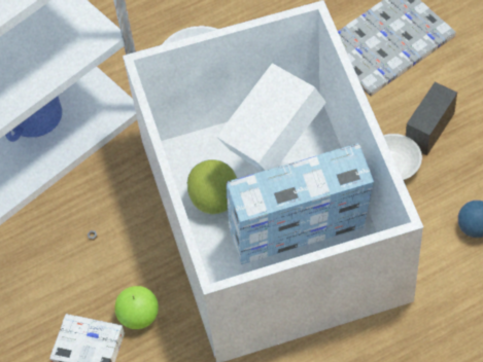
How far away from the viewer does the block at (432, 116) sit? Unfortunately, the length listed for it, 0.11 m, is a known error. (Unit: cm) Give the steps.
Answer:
True size: about 10.1 cm
Endpoints: (415, 142), (451, 88)
Size in pixels = sqrt((451 - 415)^2 + (142 - 88)^2) = 65 px
Focal length: about 1340 px
Depth = focal length * true size / size in pixels = 1340 * 10.1 / 65 = 208.2 cm
